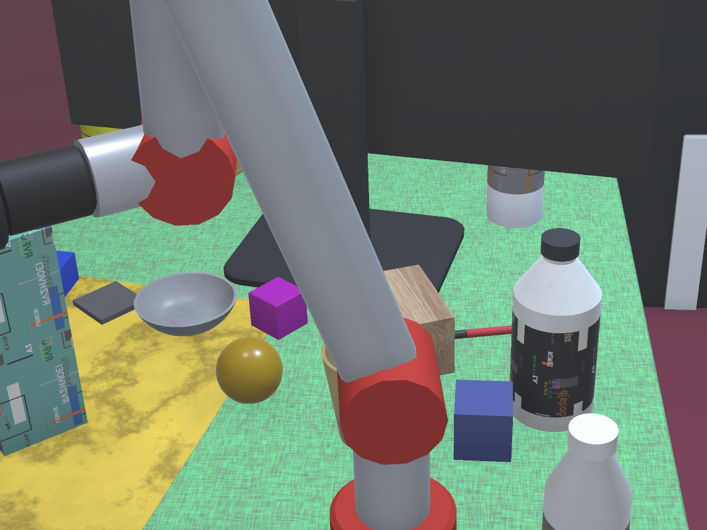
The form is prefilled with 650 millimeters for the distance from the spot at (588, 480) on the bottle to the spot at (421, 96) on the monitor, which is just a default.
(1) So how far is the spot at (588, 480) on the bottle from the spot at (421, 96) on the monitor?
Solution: My estimate is 499 millimeters.
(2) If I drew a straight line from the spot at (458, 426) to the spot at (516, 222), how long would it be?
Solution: Close to 387 millimeters.
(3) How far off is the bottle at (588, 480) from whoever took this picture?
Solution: Roughly 736 millimeters from the viewpoint.
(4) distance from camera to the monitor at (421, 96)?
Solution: Depth: 1135 millimeters.
